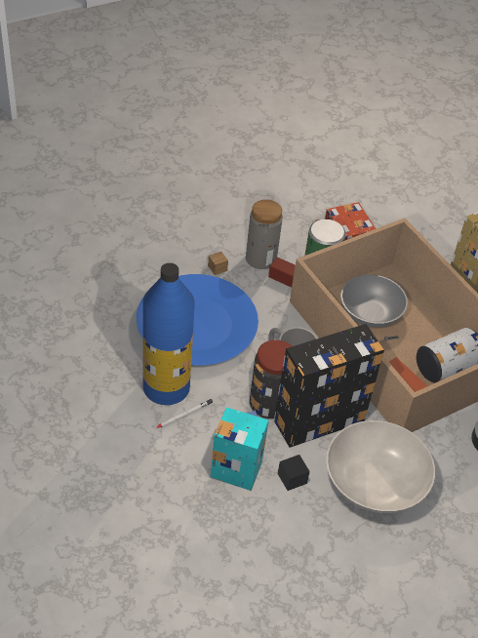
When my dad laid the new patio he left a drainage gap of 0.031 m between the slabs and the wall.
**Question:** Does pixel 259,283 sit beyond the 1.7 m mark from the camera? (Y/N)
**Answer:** Y

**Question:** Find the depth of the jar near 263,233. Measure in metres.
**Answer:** 2.1

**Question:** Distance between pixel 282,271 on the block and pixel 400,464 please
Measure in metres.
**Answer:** 0.5

